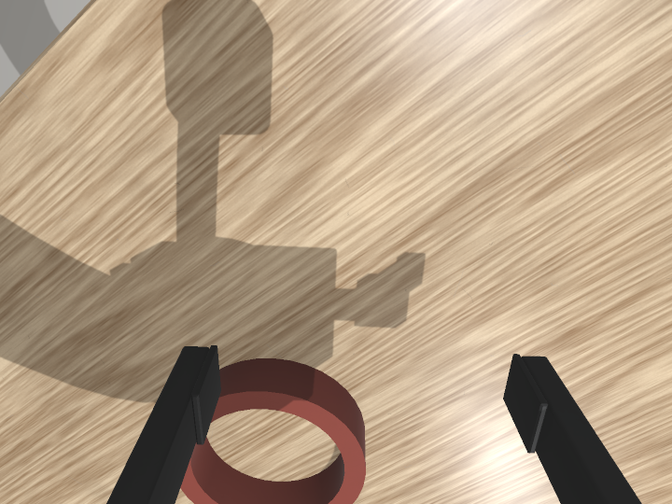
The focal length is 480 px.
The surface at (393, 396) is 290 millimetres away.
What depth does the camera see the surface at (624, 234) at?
approximately 241 millimetres

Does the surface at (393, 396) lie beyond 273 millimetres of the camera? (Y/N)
Y

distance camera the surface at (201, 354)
approximately 141 millimetres

